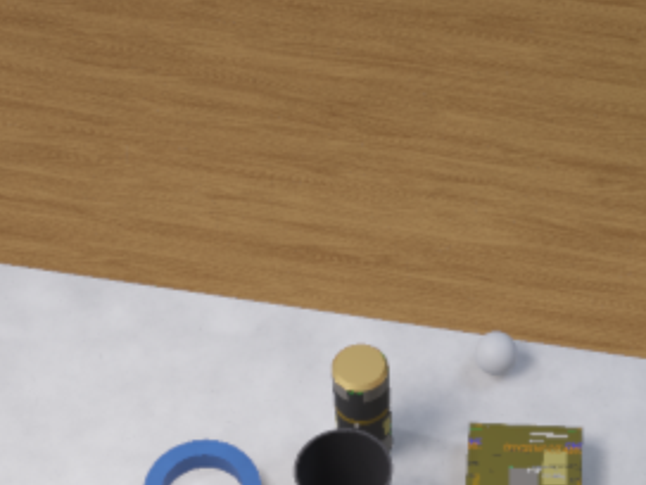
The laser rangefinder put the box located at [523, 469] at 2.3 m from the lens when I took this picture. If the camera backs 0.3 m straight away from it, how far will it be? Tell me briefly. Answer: Going by the figure you gave, it's 2.6 m.
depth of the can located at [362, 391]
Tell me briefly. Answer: 2.24 m from the camera.
